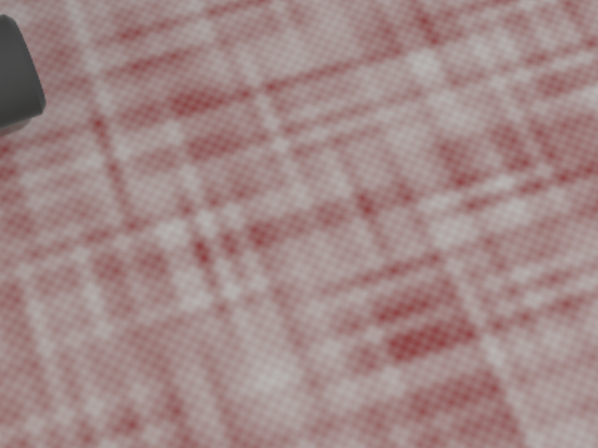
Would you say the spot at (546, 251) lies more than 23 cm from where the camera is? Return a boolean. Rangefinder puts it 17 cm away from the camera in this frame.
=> False
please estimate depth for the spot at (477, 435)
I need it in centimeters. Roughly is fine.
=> 16
